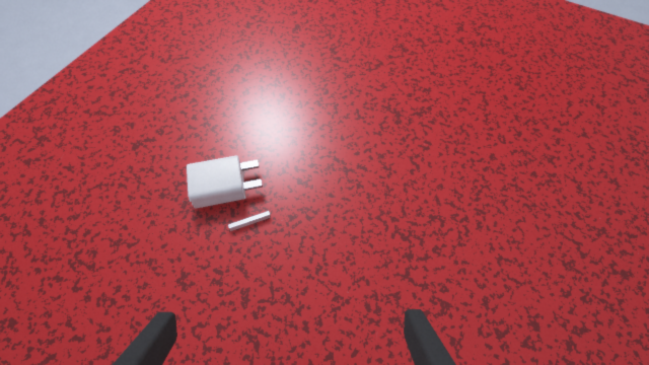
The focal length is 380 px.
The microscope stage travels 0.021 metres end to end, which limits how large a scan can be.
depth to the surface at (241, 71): 0.443 metres.
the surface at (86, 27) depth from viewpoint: 1.644 metres.
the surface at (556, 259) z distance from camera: 0.332 metres.
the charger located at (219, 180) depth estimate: 0.342 metres.
